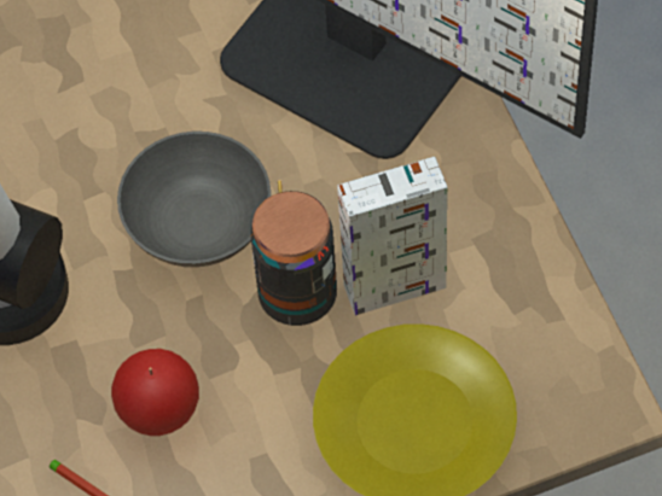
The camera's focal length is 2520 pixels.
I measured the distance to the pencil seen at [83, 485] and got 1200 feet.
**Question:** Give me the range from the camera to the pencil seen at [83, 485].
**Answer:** I think there's been a mix-up: it looks like 7.6 feet, not 1200 feet.

